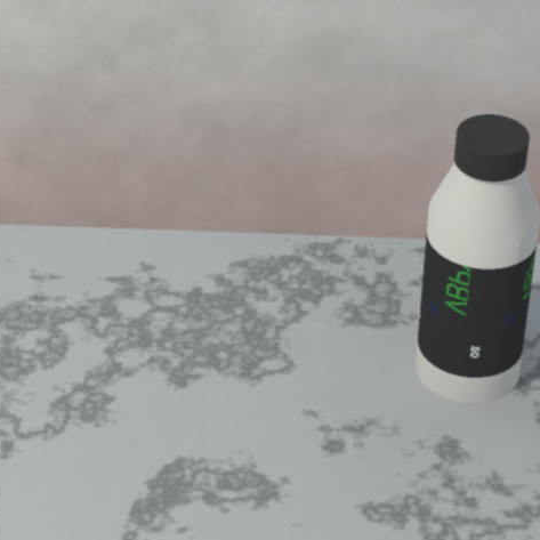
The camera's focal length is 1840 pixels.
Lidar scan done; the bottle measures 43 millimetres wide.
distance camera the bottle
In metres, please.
0.718 m
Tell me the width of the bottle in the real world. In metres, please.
0.043 m
